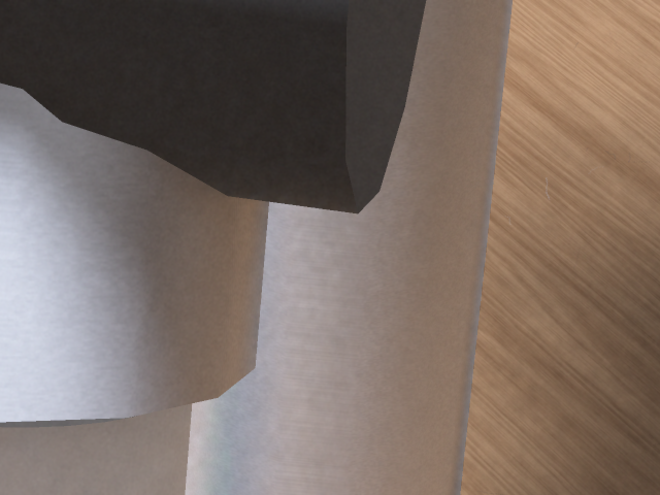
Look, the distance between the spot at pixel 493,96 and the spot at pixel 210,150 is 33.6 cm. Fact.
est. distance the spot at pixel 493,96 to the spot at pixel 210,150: 33.6 cm
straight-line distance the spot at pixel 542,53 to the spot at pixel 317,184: 94.6 cm
